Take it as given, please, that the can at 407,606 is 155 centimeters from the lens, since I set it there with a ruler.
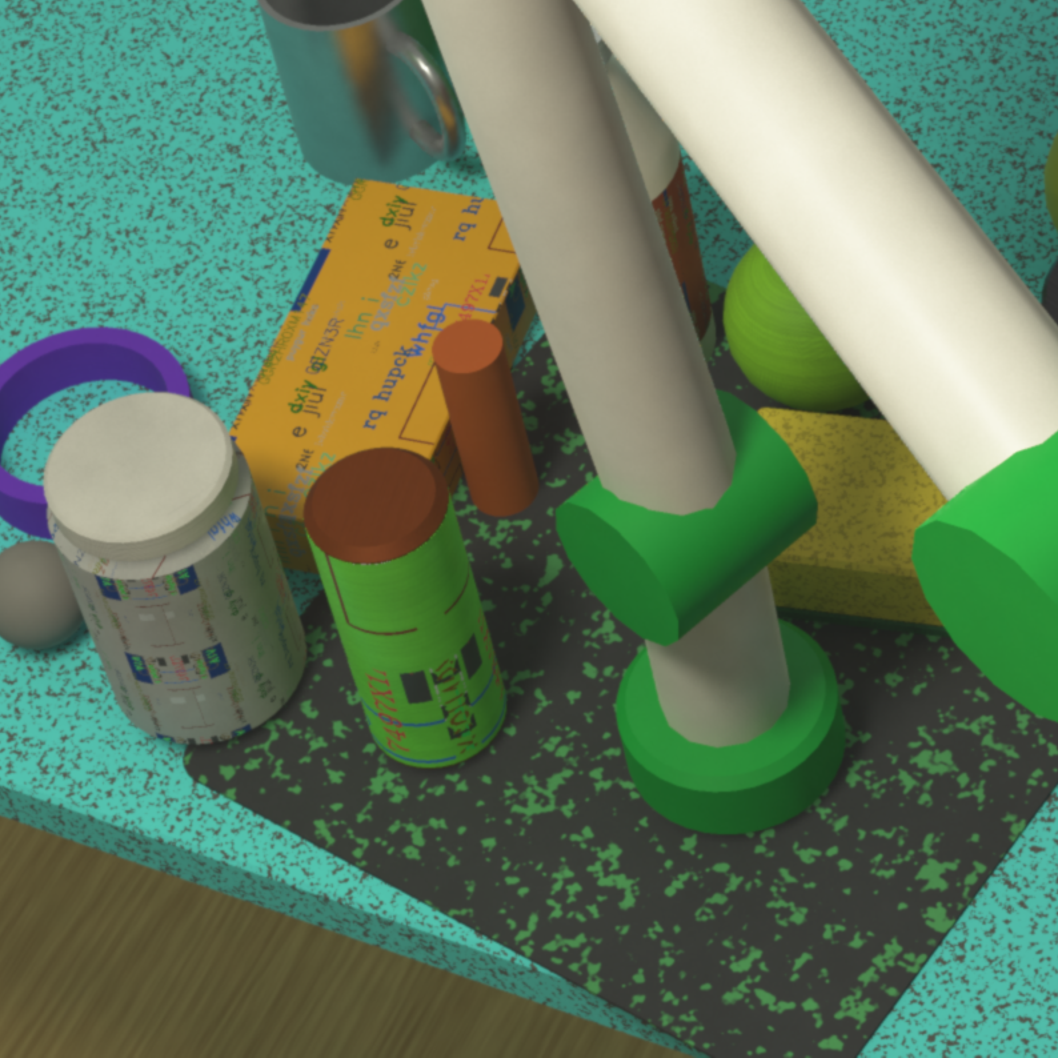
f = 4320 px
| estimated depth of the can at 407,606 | 155 centimeters |
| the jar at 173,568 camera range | 157 centimeters |
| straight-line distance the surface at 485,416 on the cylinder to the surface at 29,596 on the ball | 19 centimeters |
